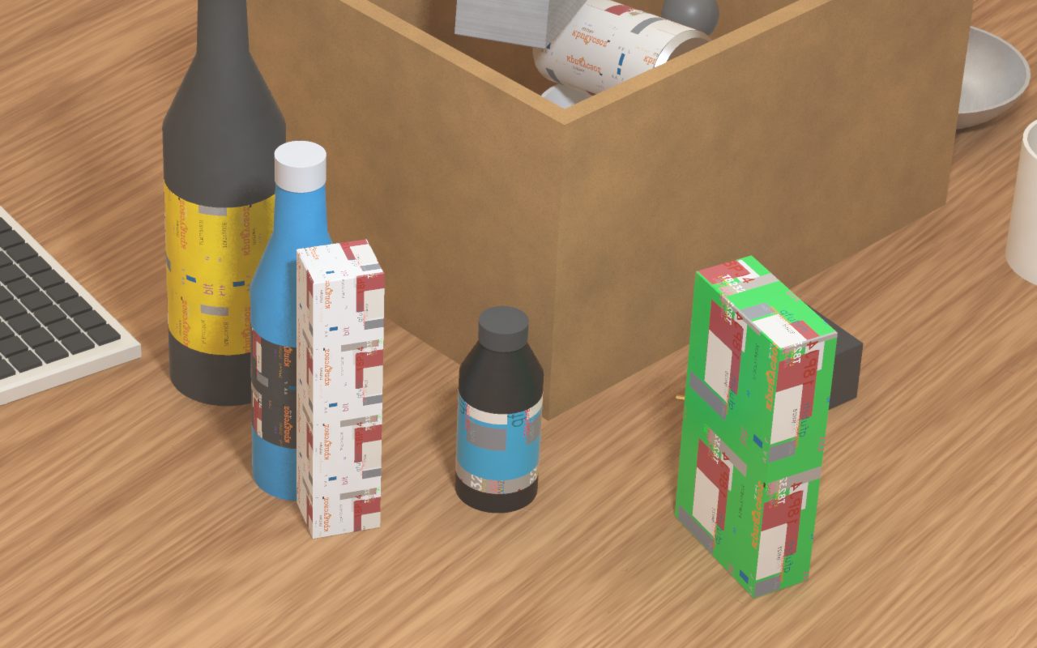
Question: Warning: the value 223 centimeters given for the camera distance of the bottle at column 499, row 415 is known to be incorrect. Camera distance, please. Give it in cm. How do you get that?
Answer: Actual span ≈ 13.3 cm
Opposite edges: (495, 513), (504, 306)
Span in pixels = √((504 − 495)² + (513 − 306)²) = 207 px
Focal length ≈ 3090 px
Distance from the camera = focal length × actual span / span in pixels = 3090 × 13.3 / 207 = 198.5 cm
